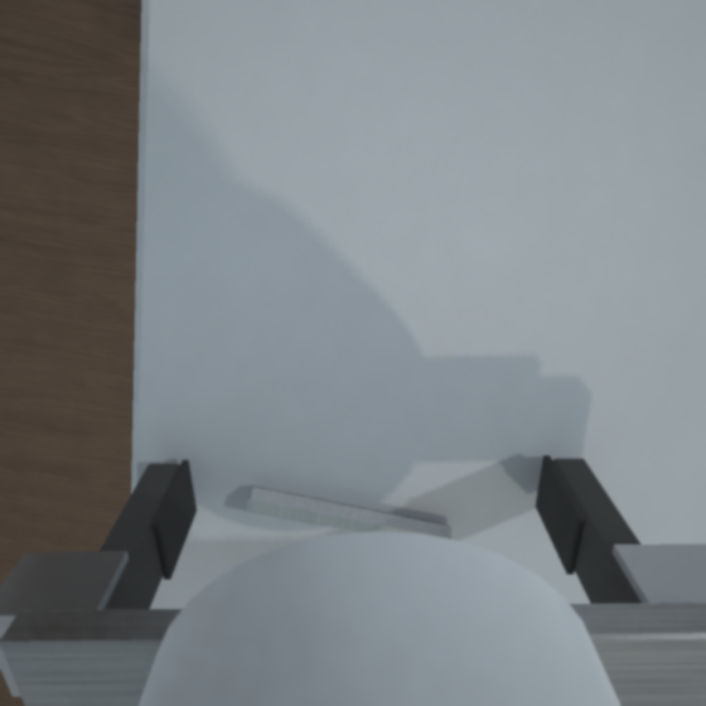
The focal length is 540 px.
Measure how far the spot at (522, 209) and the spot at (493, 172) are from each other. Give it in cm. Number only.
0.9
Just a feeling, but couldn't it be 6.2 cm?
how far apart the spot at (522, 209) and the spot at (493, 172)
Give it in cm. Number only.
0.9
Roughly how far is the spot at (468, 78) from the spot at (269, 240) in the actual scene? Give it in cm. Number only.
4.7
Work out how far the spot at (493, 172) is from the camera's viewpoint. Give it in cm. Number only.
10.2
